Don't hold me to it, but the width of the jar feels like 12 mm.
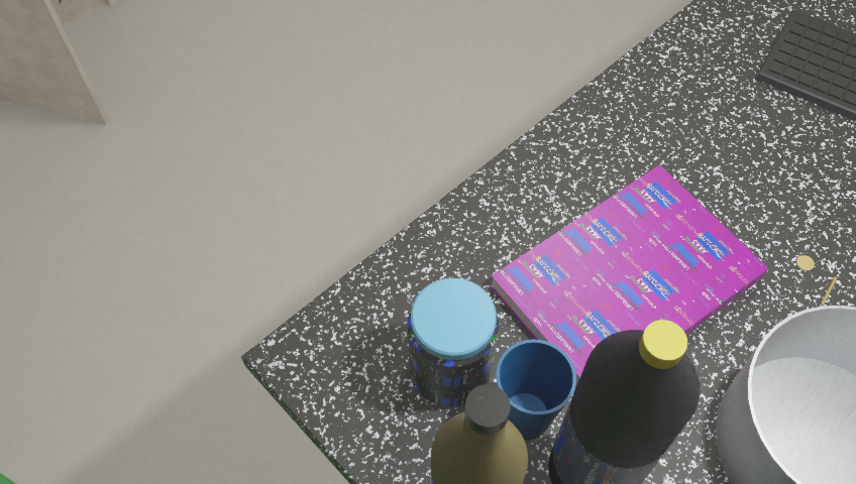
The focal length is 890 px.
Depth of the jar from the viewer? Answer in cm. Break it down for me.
True span ~ 8.1 cm
Edges: (408, 342), (496, 342)
Apparent span = 496 - 408 = 88 px
Distance = focal length * true span / apparent span = 890 * 8.1 / 88 = 81.9 cm
